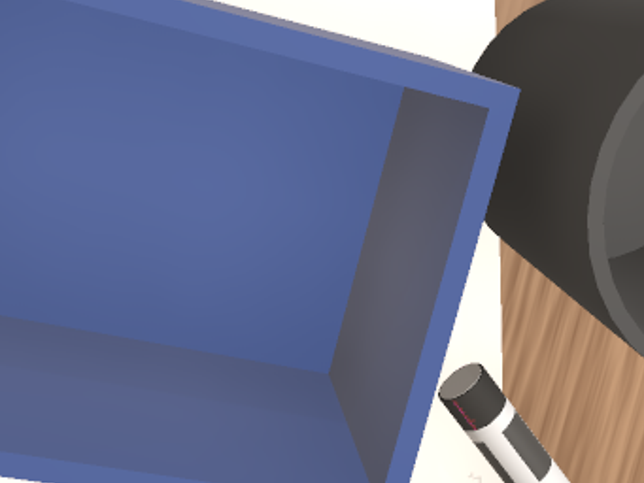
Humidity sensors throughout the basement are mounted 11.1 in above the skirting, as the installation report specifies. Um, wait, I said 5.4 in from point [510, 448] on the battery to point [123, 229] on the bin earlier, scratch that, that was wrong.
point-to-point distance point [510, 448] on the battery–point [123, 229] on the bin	4.5 in
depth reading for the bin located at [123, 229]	10.2 in
